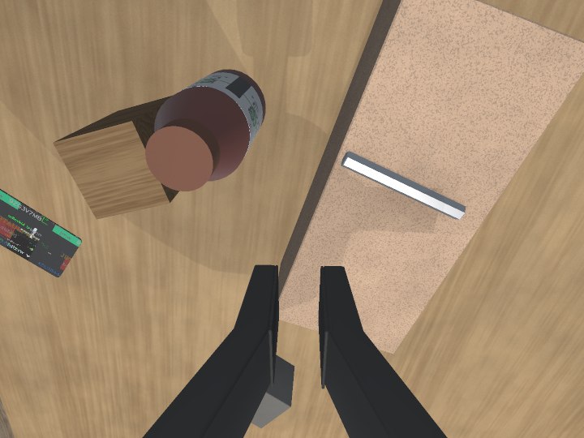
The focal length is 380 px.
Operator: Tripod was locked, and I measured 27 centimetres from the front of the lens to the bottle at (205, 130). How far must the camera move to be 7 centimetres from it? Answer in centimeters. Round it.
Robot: 20 centimetres
